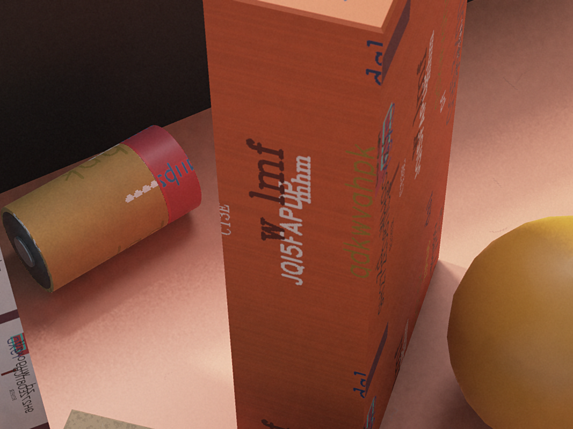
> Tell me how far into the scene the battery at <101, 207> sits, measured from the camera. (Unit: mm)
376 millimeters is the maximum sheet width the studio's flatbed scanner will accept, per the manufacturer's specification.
472
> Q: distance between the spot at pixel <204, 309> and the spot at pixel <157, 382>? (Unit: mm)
32
